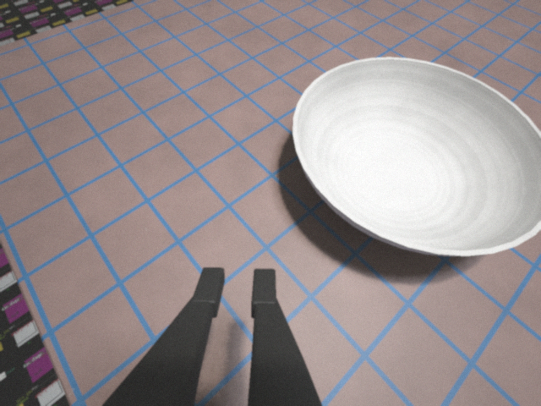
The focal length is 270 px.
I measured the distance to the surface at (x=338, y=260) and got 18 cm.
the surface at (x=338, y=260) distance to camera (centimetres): 18
